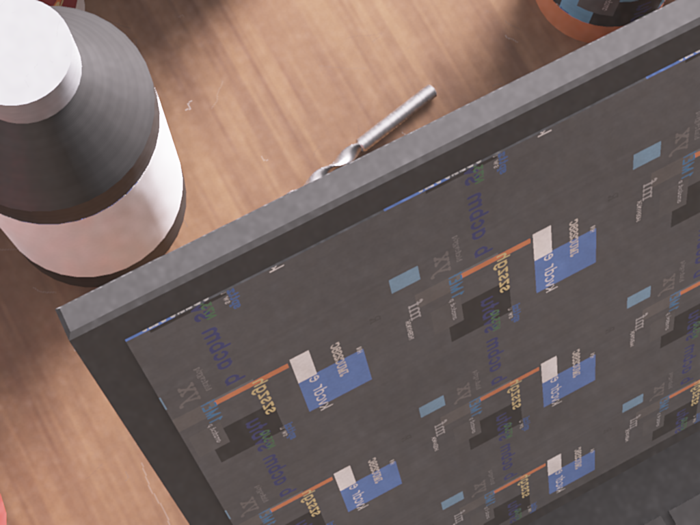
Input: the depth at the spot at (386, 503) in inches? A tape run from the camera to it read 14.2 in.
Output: 14.2 in
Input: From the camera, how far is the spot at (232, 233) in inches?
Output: 9.9 in
